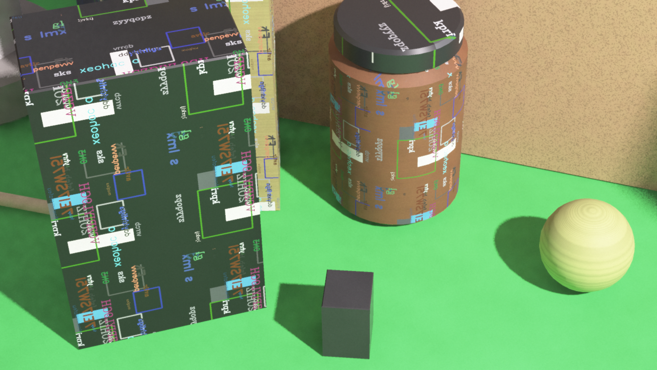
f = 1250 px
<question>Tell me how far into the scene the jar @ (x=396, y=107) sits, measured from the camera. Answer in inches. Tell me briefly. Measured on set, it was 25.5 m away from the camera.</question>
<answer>About 25.5 inches, going by the photo. Is 25.5 m a typo?</answer>
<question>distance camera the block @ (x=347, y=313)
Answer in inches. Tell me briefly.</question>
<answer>24.1 inches or so.</answer>
